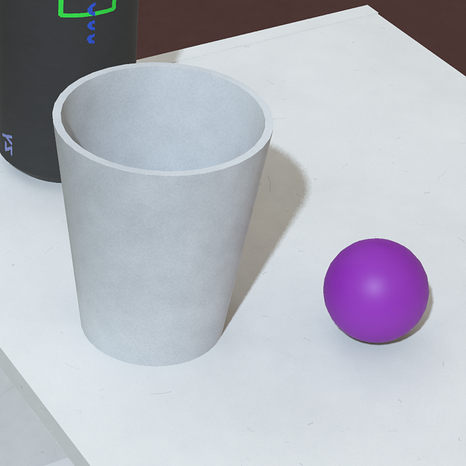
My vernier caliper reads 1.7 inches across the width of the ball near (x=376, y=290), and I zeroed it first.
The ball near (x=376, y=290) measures 1.7 inches across.
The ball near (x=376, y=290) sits 26.9 inches from the camera.
